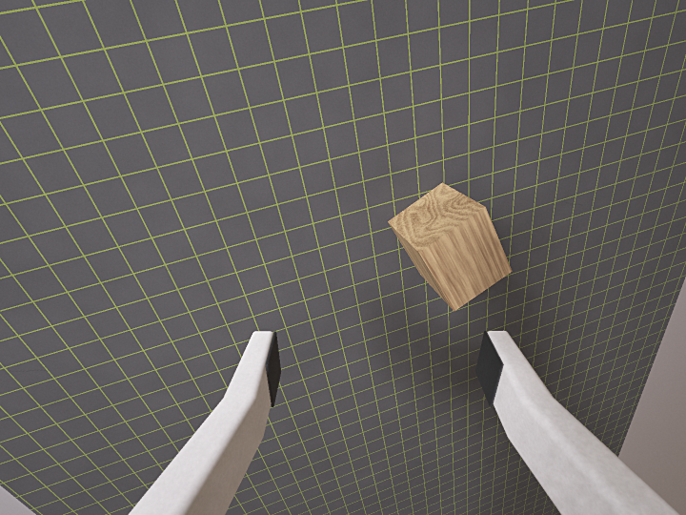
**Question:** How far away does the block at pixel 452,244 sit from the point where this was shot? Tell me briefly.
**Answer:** About 20.9 cm from the camera.

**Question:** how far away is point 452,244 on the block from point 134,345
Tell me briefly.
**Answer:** 21.1 cm or so.

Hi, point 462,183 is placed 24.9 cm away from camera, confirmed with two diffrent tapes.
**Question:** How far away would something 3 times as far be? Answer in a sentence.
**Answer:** That comes to 74.7 cm.

